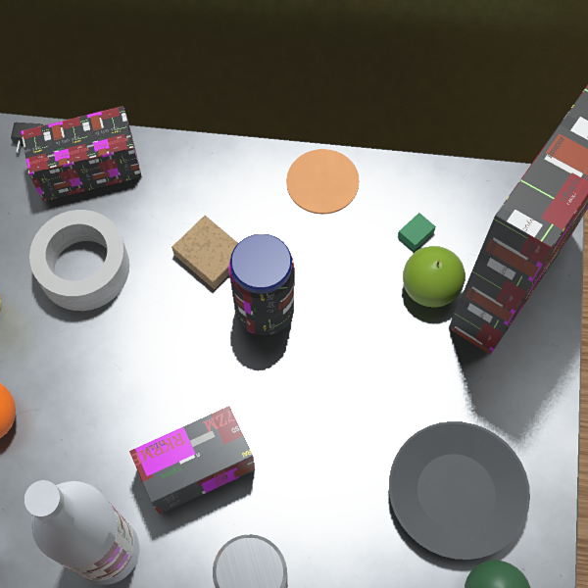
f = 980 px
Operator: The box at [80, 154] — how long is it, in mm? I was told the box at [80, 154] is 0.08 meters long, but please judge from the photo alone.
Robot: 133
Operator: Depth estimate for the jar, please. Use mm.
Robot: 1040
